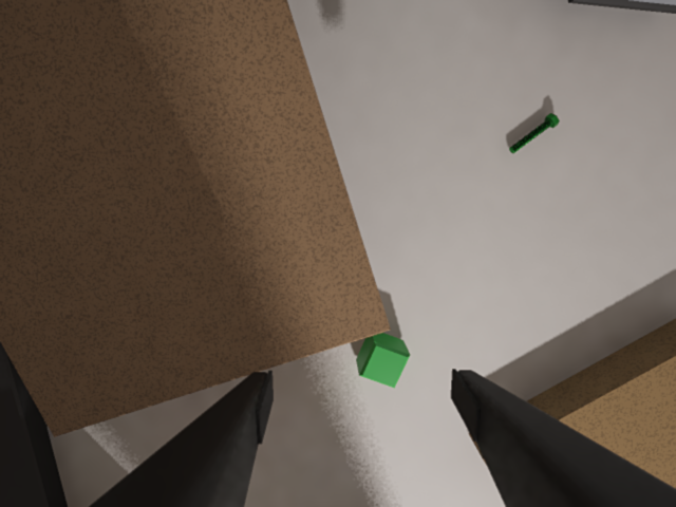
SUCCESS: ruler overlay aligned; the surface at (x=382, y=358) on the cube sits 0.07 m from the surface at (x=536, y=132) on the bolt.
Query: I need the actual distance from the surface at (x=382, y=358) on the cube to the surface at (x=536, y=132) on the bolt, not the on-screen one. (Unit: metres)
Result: 0.07 m
